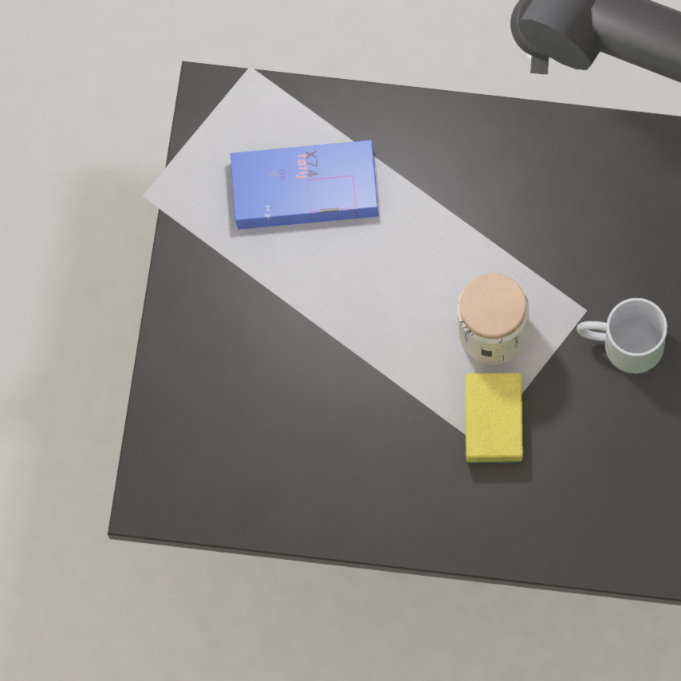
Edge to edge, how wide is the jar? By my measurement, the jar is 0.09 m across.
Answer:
Width-wise, the jar comes in at 0.09 m.
